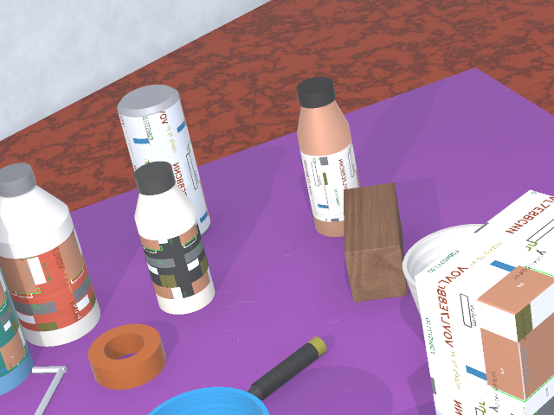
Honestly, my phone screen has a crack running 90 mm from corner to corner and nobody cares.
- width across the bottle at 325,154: 42 mm
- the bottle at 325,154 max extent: 136 mm
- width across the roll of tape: 55 mm
